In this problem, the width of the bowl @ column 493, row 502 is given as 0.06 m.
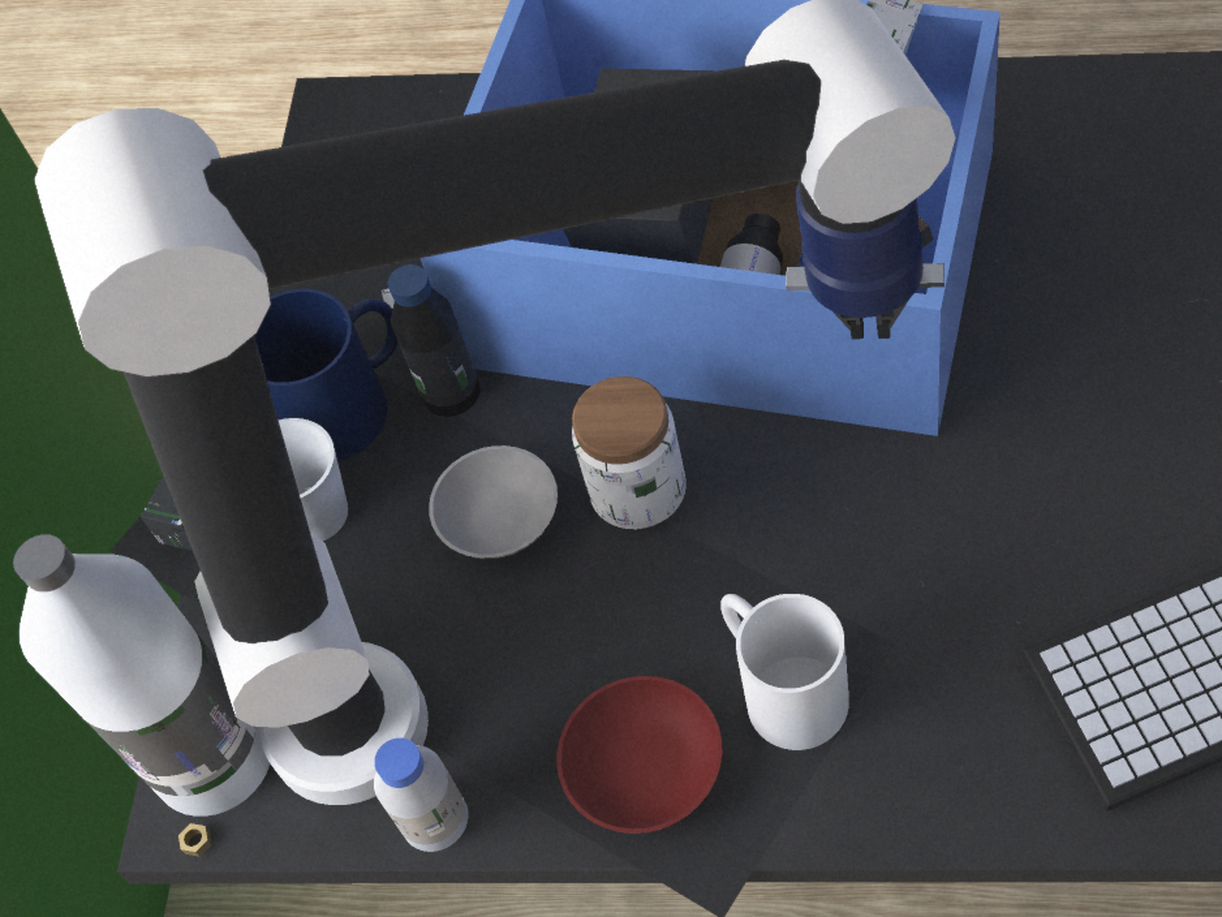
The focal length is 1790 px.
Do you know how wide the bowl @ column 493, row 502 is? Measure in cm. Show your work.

Real size ≈ 6.0 cm (as stated)
There's nothing to calculate: the width is 6.0 cm.
